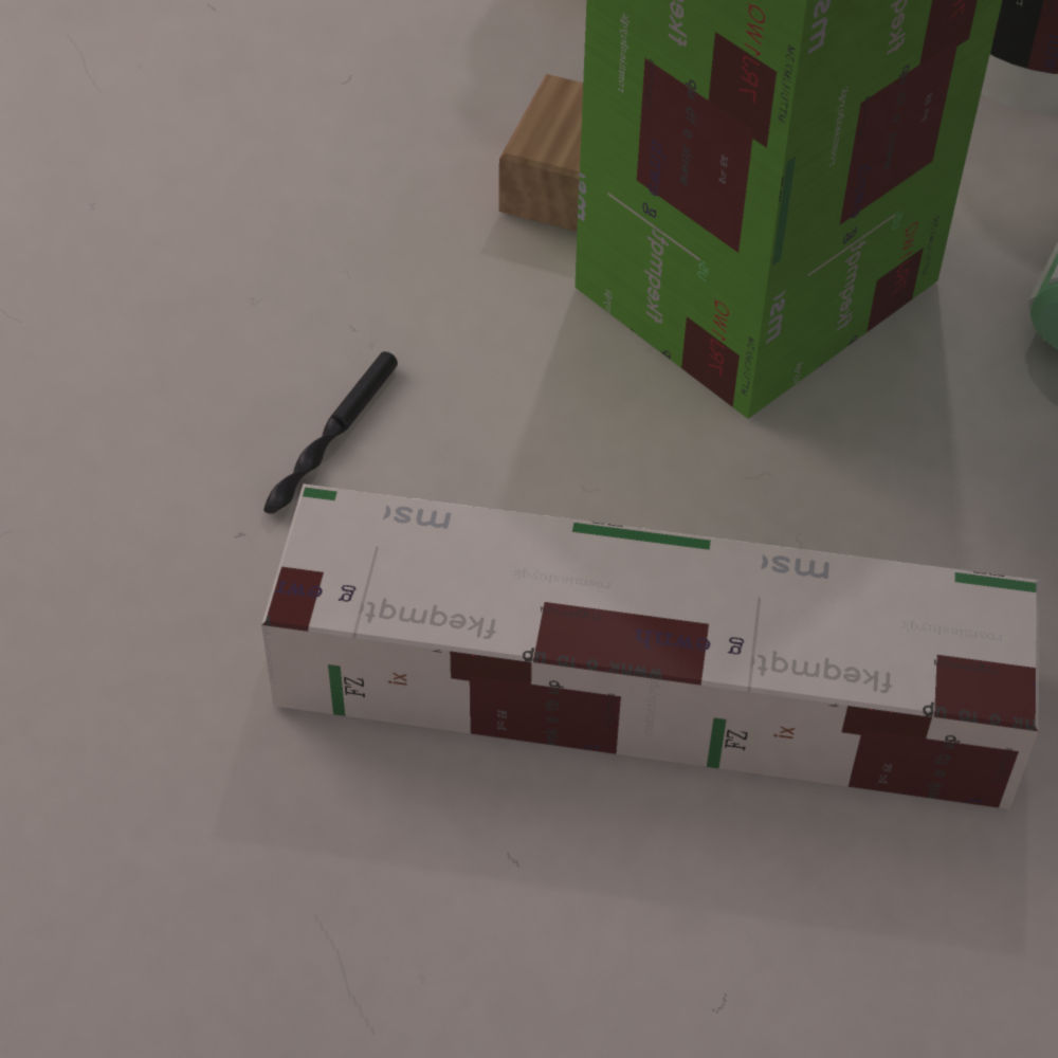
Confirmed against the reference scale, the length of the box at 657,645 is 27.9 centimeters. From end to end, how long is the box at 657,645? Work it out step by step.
Real size ≈ 27.9 cm, as given
No estimate is needed, so the answer is 27.9 cm.
